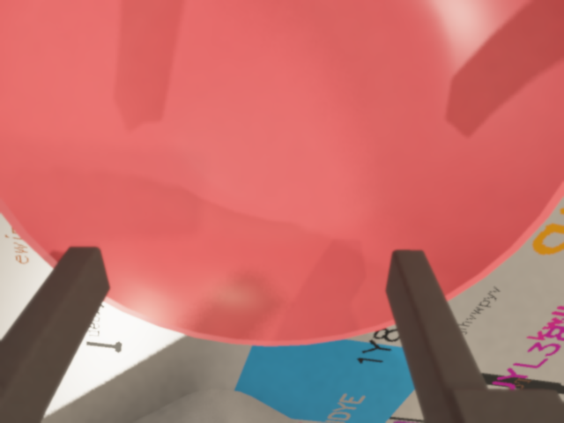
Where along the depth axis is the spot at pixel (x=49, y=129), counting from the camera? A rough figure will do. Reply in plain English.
About 12 cm from the camera.
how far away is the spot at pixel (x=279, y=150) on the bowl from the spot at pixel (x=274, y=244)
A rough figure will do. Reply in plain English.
Close to 4 cm.
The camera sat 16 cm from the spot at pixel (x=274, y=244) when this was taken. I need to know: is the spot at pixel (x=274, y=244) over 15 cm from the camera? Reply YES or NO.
YES
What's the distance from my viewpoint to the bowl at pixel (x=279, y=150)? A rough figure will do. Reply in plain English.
The depth is 14 cm.
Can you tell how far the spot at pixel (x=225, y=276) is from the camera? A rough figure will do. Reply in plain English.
That's 16 cm.
